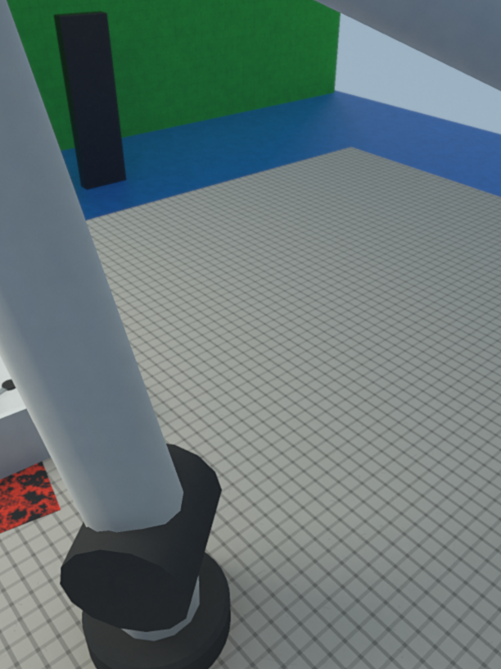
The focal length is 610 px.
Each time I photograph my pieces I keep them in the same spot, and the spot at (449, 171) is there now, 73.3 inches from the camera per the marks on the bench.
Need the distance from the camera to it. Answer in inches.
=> 73.3 inches
